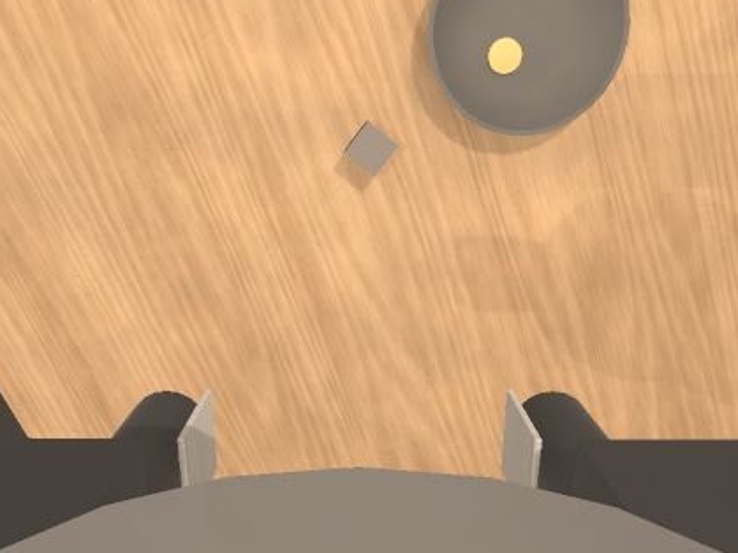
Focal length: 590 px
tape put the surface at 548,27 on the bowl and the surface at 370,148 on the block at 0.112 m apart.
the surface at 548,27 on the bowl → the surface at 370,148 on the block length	0.112 m
